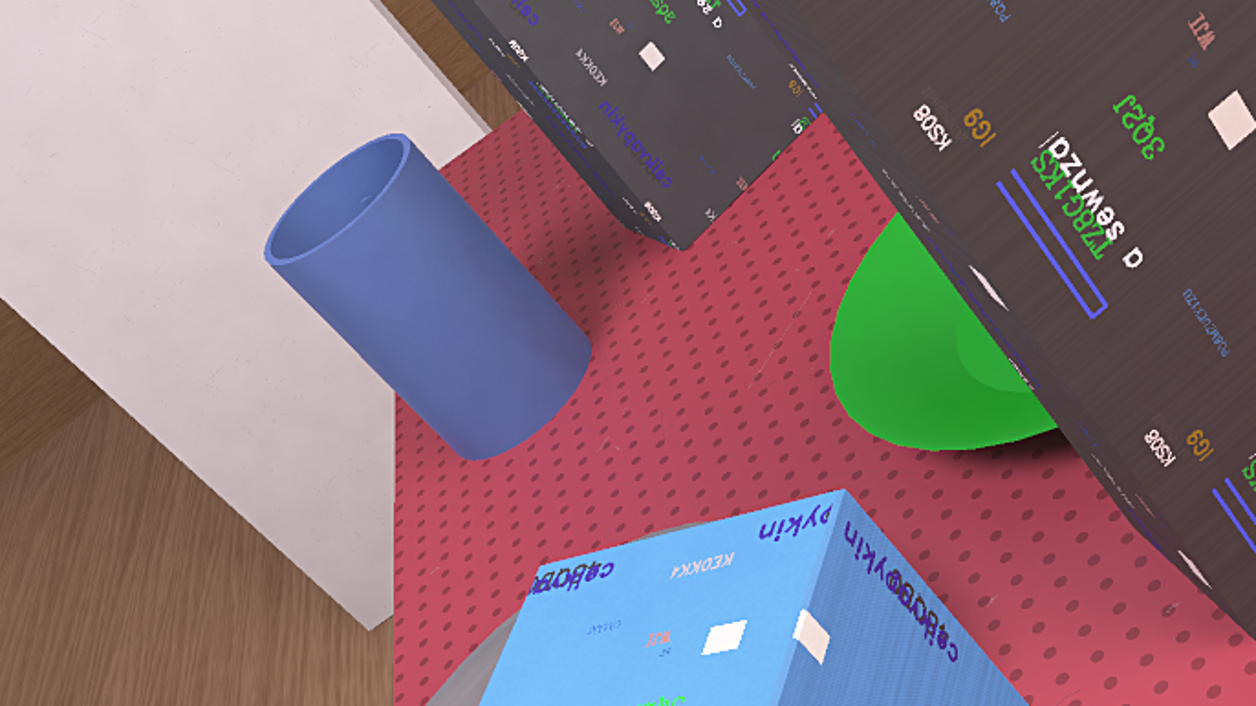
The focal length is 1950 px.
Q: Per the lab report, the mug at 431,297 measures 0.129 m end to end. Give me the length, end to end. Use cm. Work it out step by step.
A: Physical size = 12.9 cm, as given
So the length is 12.9 cm.
